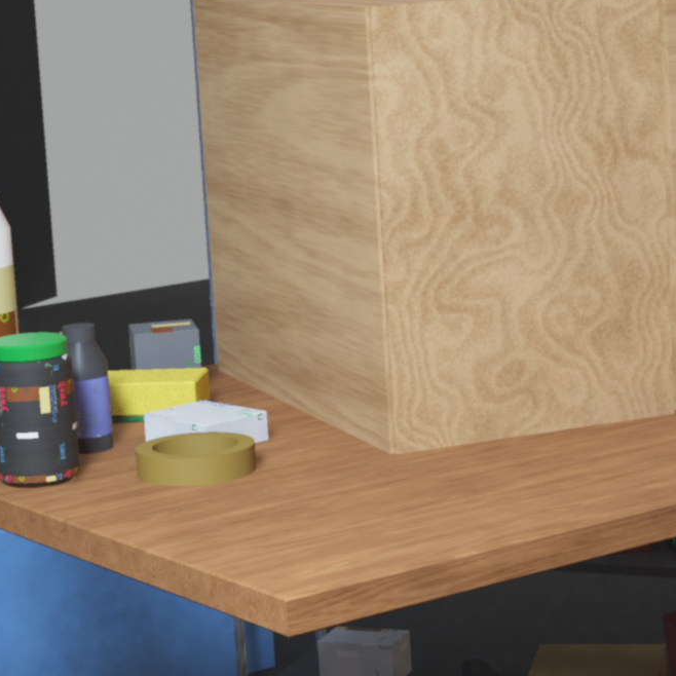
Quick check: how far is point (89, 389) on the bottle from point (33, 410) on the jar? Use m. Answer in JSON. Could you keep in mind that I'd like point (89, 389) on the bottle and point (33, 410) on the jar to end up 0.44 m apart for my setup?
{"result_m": 0.14}

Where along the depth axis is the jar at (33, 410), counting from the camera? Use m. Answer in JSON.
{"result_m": 2.18}

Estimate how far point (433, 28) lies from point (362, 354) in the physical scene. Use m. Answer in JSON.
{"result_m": 0.3}

